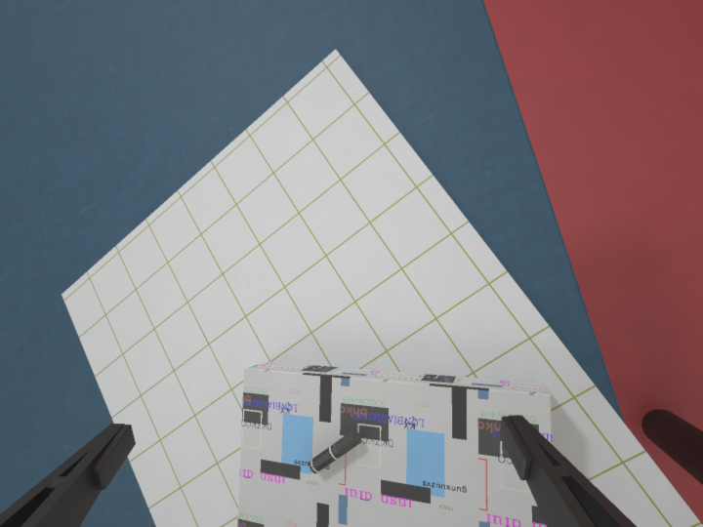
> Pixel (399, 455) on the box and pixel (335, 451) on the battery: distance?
4.7 centimetres
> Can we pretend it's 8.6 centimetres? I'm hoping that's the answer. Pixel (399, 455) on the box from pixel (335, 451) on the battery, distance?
4.7 centimetres
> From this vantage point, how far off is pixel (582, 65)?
116.1 centimetres
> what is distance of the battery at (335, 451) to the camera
29 centimetres
